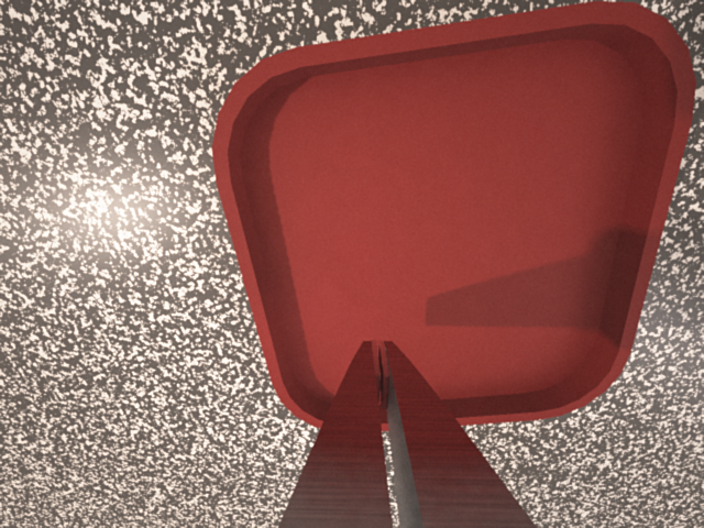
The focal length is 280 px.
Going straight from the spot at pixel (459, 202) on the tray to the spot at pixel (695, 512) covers 29.5 cm.
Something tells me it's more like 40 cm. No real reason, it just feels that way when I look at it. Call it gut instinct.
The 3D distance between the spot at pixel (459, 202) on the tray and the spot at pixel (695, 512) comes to 29.5 cm.
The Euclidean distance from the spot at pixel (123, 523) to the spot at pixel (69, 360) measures 15.4 cm.
